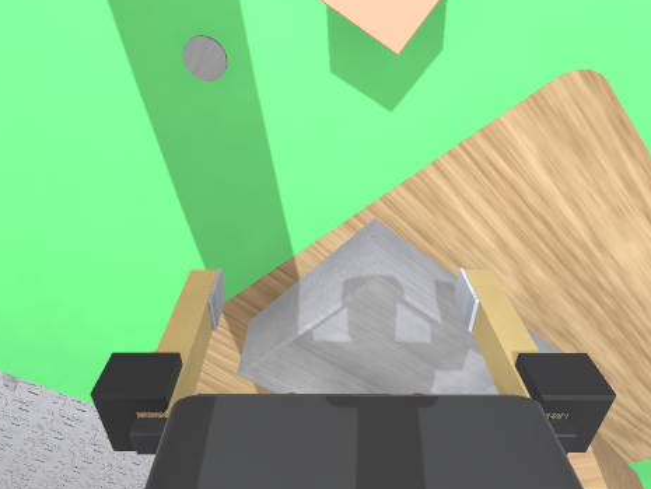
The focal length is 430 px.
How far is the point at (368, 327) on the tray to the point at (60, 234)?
approximately 23.2 cm
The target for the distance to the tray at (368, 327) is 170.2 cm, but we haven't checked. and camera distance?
approximately 33.3 cm
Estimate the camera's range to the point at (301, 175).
approximately 24.7 cm
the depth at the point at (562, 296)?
approximately 29.9 cm
